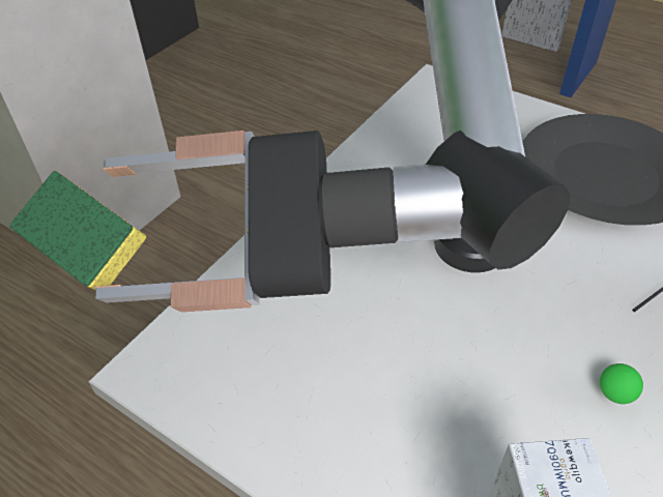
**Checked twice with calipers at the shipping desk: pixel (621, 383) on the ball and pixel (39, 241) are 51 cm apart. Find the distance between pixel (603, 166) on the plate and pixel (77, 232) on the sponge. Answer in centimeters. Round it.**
I get 69 cm.

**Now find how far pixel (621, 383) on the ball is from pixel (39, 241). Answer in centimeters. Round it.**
I get 51 cm.

